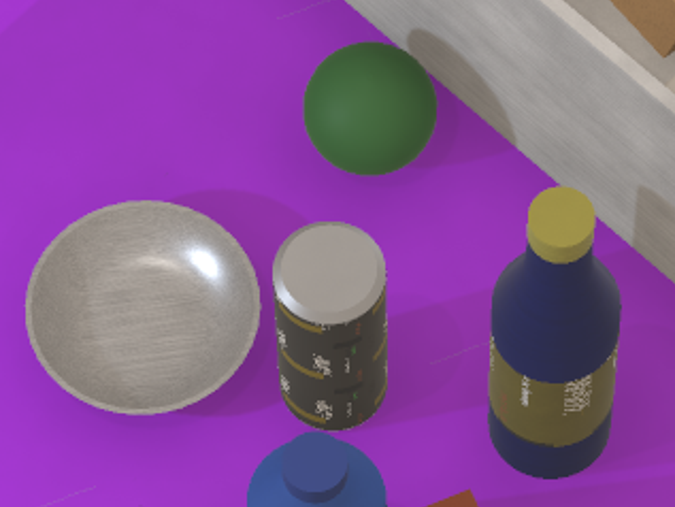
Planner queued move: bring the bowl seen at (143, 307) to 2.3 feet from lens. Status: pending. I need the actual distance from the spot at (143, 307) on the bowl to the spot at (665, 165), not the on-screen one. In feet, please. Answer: roughly 0.9 feet
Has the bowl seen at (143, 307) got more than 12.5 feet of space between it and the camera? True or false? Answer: false
